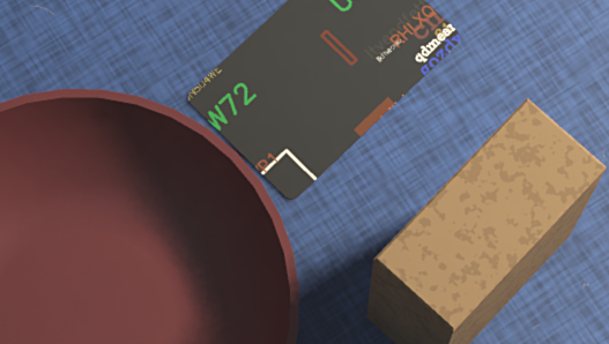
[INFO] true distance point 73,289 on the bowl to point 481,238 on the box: 0.161 m
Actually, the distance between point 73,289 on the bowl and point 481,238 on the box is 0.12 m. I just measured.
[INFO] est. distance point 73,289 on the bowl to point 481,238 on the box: 0.12 m
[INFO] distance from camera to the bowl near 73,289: 0.517 m
